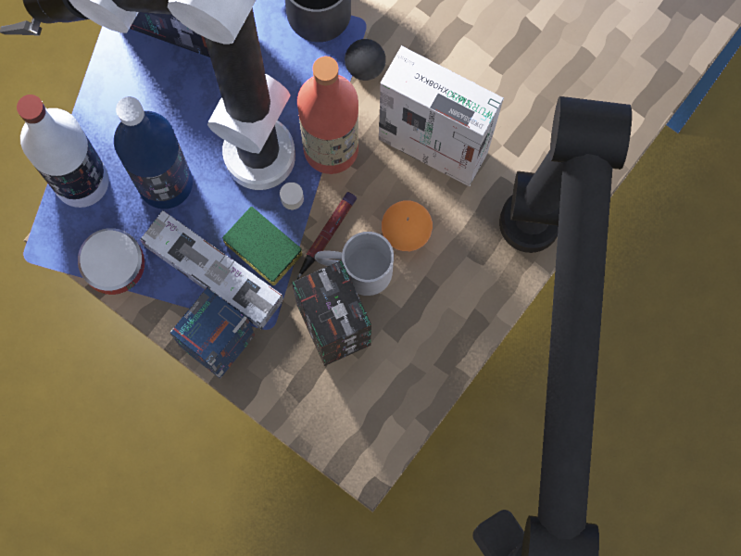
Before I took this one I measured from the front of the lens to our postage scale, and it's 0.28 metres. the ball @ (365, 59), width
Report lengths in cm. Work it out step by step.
Distance from the camera ≈ 189.0 cm
Edges: (345, 59), (385, 59)
Size in the image = 385 - 345 = 40 px
Focal length ≈ 1390 px
Physical size = distance from the camera × size in the image / focal length = 189.0 × 40 / 1390 = 5.4 cm
